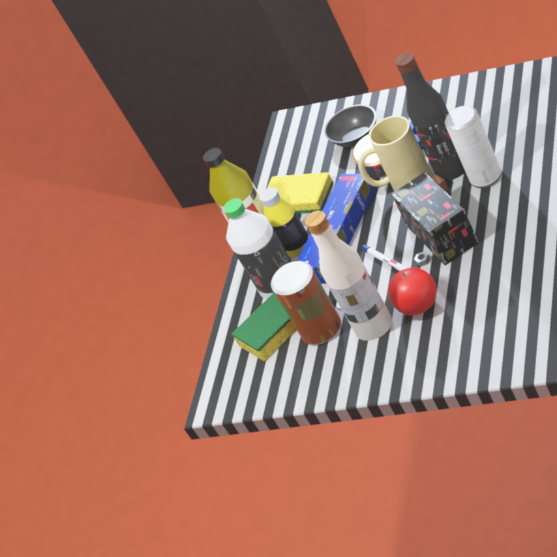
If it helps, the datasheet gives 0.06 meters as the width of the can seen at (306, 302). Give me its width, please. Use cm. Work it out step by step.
True size ≈ 6.0 cm, as given
There's nothing to calculate: the width is 6.0 cm.
